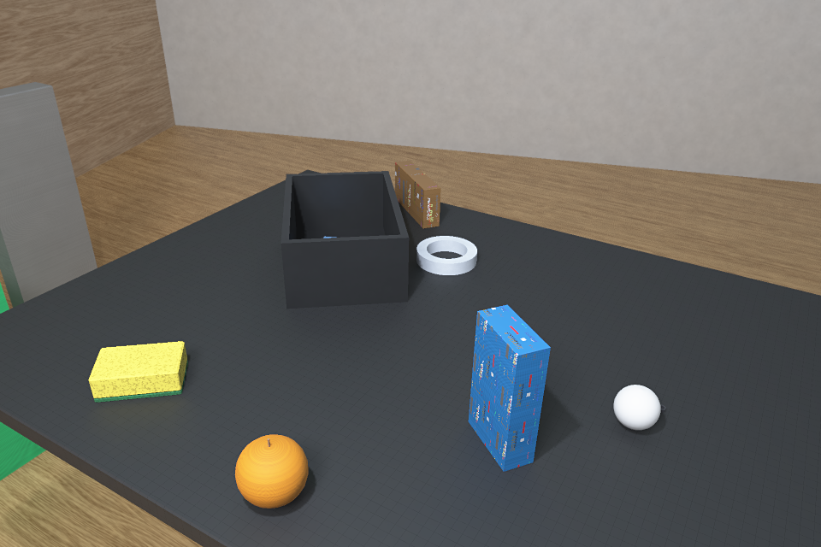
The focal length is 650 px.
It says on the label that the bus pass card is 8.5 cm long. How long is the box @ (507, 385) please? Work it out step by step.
Depth ~ 75.8 cm
Edges: (502, 469), (515, 312)
Apparent size = sqrt((515 - 502)**2 + (469 - 312)**2) = 158 px
Actual size = depth * apparent size / focal length = 75.8 * 158 / 650 = 18.4 cm
